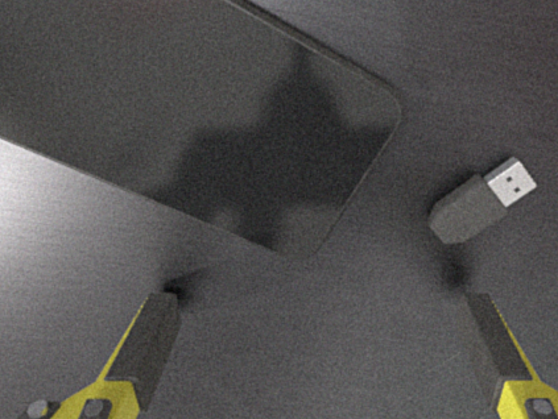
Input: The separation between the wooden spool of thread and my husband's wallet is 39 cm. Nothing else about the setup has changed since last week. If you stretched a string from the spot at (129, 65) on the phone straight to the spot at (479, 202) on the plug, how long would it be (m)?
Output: 0.113m
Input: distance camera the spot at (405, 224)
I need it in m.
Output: 0.149m
